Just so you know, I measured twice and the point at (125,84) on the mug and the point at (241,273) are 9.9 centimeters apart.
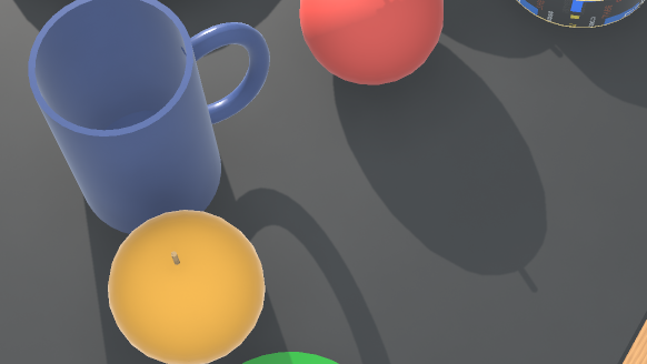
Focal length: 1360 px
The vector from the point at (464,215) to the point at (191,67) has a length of 13.1 centimeters.
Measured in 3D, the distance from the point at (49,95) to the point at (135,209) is 5.4 centimeters.
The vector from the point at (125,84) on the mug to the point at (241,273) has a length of 9.9 centimeters.
